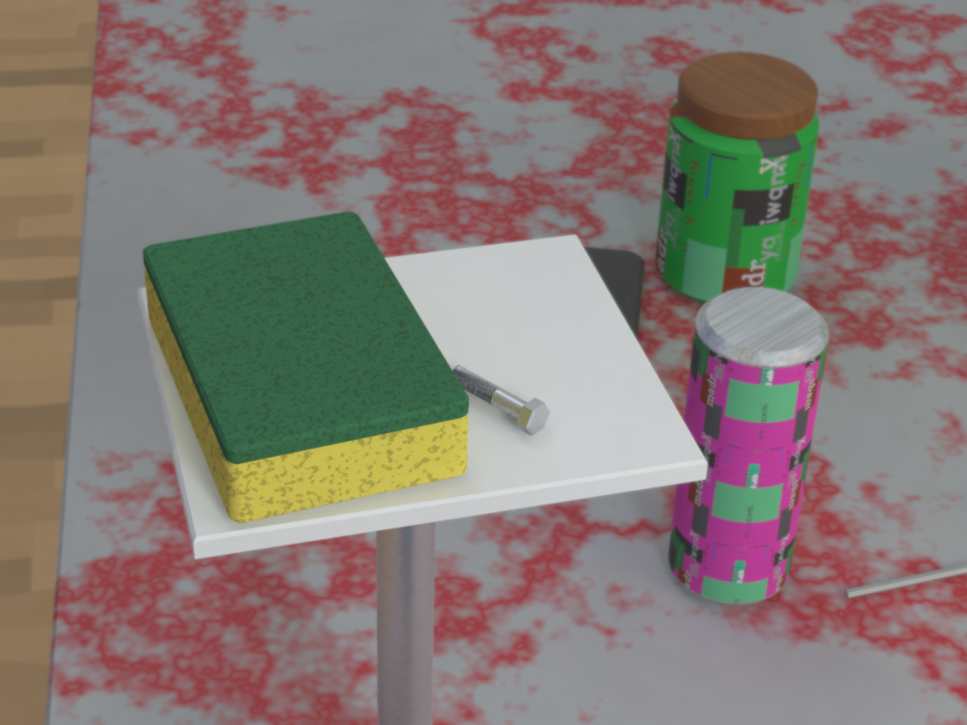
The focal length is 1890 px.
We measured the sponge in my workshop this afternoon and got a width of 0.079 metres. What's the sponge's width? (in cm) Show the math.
Physical span = 7.9 cm, as given
So the width is 7.9 cm.
